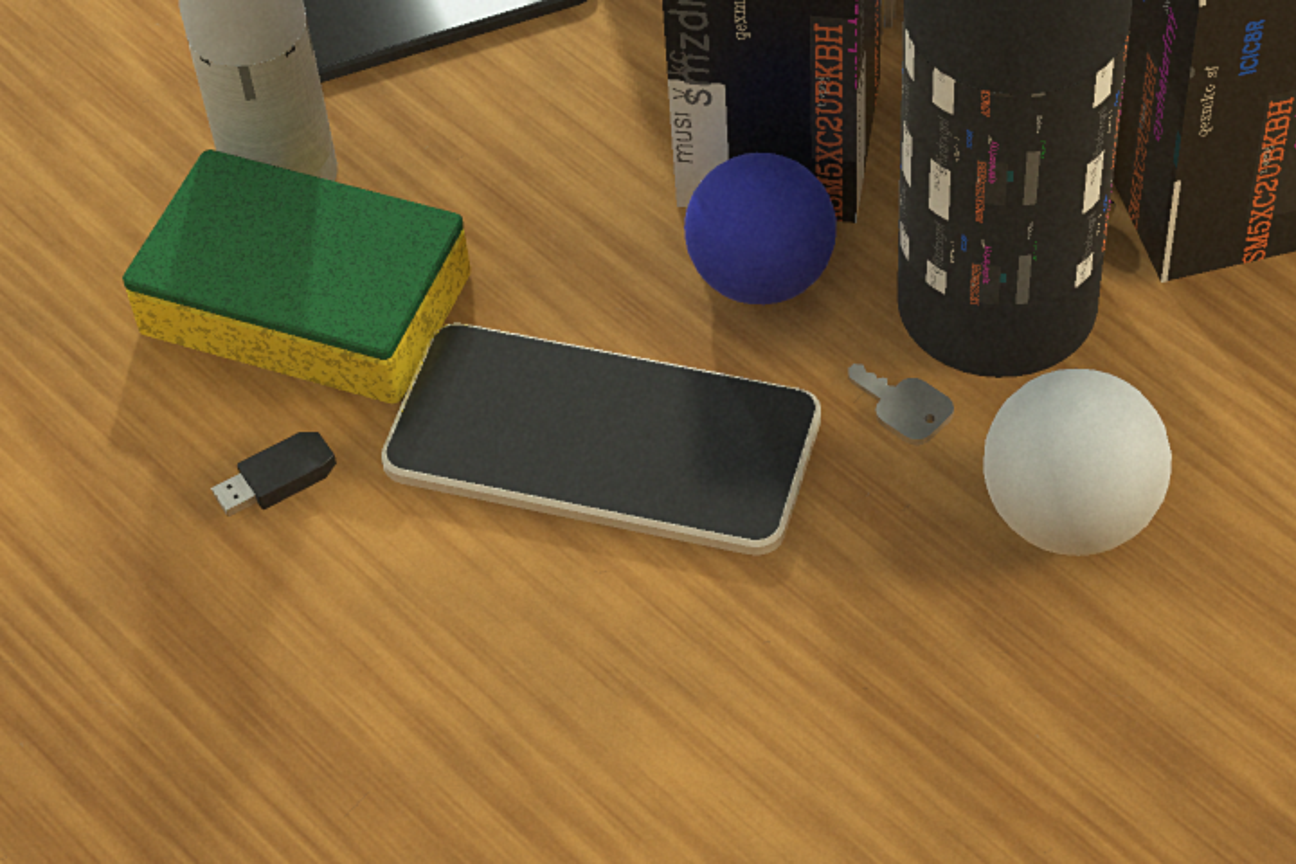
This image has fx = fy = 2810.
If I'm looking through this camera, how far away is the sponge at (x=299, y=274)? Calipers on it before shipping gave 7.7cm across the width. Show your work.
Real size ≈ 7.7 cm (your figure)
Opposite edges: (270, 370), (323, 179)
Size in the image = √((323 − 270)² + (370 − 179)²) = 198 px
Distance from the camera = focal length × real size ÷ size in the image = 2810 × 7.7 ÷ 198 = 109.3 cm
